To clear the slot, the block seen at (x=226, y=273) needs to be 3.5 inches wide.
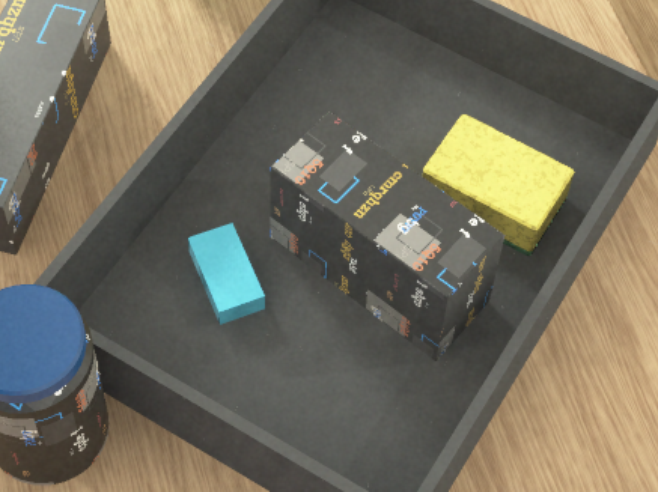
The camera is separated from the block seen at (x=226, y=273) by 43.8 inches.
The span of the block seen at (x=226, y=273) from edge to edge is 1.4 inches.
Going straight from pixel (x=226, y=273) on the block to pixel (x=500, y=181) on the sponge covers 8.3 inches.
